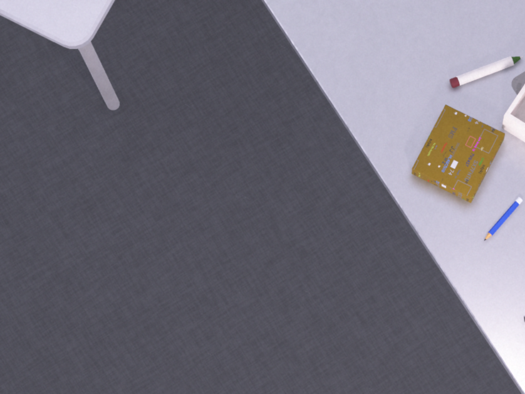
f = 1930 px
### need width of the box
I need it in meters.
0.11 m

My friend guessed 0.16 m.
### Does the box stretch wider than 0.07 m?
yes

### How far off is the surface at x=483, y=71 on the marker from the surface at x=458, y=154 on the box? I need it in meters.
0.16 m

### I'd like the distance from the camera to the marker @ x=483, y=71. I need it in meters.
3.26 m

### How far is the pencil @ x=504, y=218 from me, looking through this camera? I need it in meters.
3.22 m

